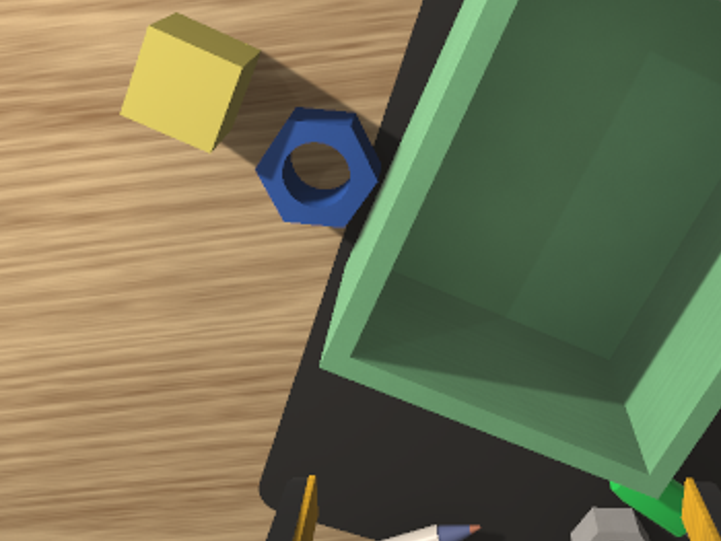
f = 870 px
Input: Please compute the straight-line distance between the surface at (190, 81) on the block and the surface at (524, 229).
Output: Roughly 112 millimetres in a straight line.
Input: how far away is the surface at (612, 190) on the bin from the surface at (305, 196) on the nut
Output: 97 millimetres
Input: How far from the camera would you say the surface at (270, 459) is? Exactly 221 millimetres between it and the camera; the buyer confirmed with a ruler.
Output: According to the information above, 221 millimetres.
